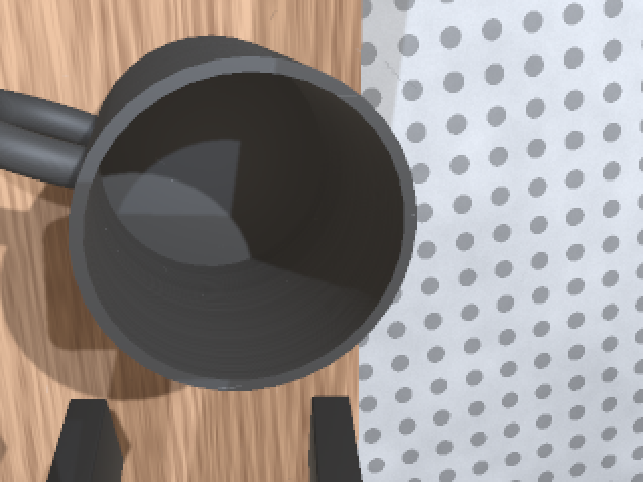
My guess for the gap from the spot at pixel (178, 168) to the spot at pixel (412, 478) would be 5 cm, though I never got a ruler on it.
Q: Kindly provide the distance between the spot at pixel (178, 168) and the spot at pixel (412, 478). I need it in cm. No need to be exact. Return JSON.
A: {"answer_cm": 16}
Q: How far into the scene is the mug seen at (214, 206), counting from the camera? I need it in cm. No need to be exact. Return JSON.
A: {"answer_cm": 22}
